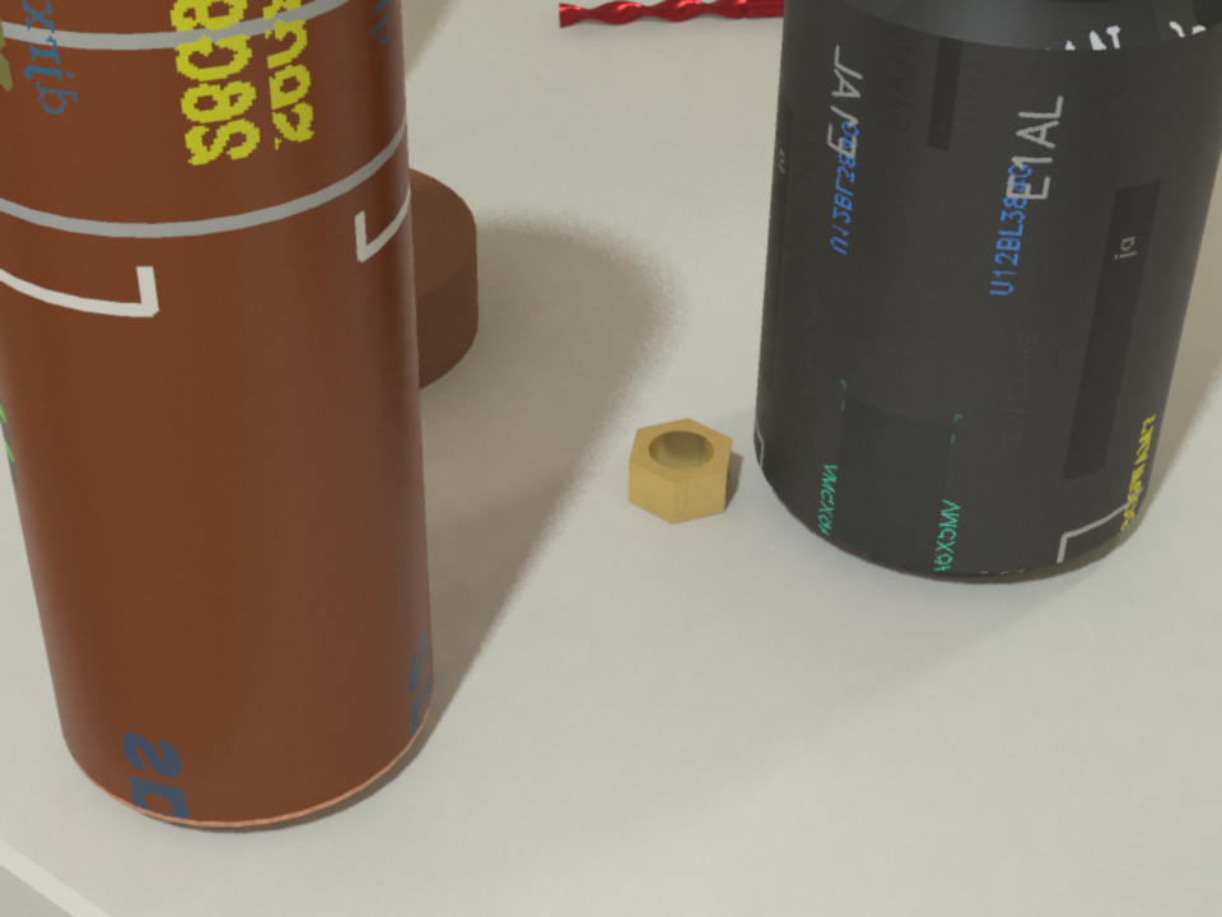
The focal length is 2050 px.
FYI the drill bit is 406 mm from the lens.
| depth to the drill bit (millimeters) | 406 |
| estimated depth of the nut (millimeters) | 278 |
